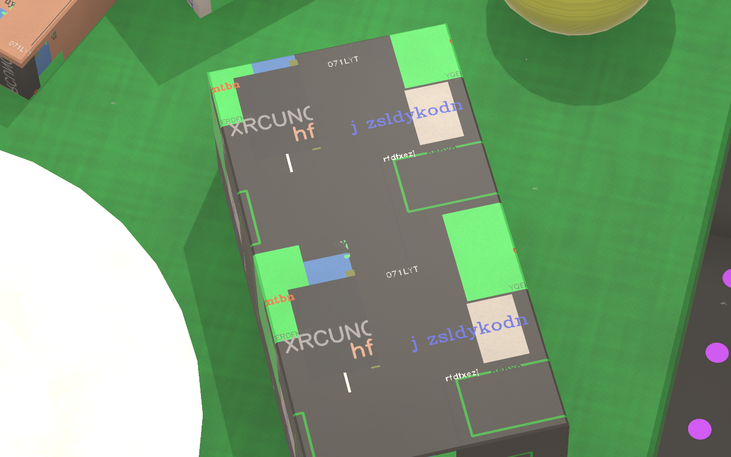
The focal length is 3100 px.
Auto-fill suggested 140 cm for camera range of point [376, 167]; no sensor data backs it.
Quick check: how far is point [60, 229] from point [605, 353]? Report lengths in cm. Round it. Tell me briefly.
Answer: About 20 cm.
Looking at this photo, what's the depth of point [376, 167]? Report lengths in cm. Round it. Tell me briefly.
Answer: I'd estimate 107 cm.
